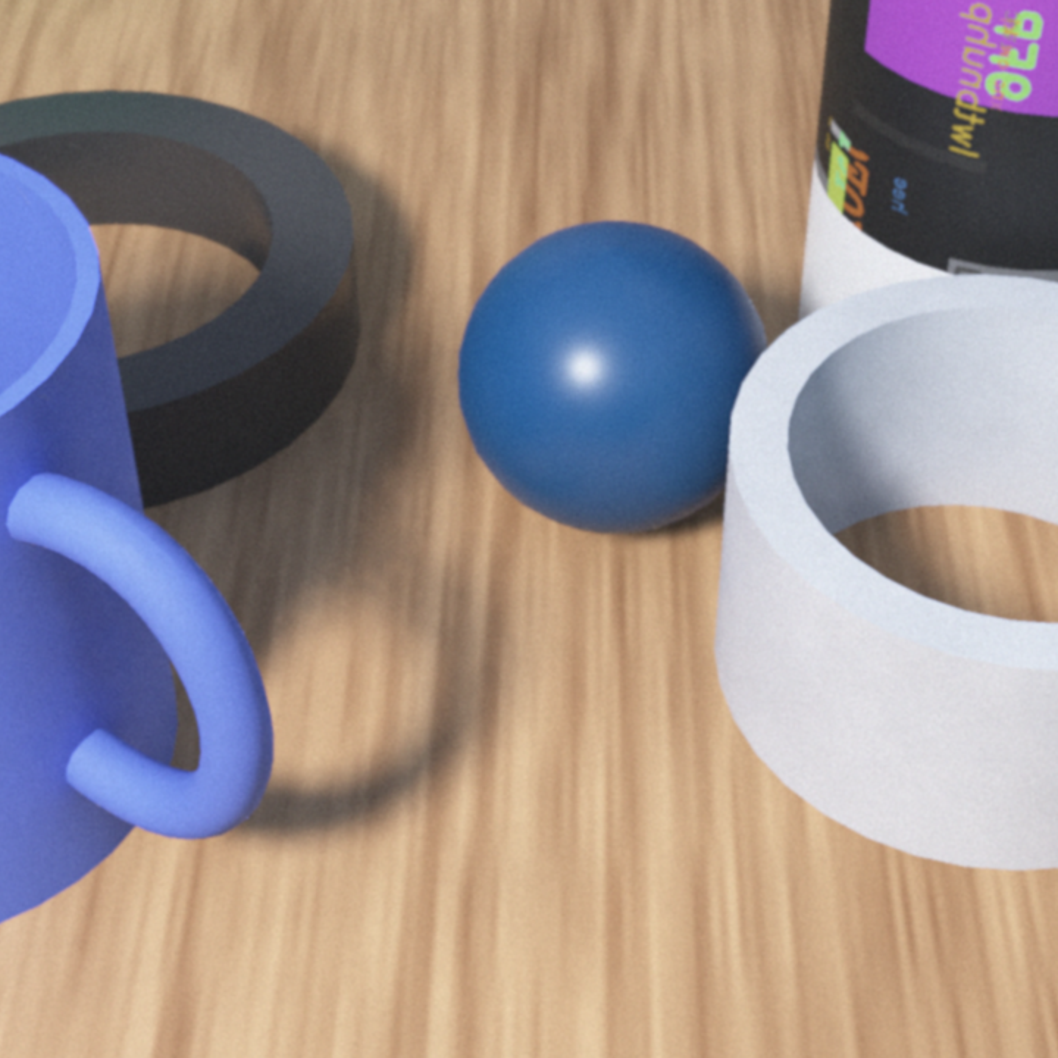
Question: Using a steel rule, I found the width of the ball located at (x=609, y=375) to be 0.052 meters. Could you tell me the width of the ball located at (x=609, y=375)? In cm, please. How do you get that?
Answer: Physical size = 5.2 cm (your figure)
Answer: 5.2 cm
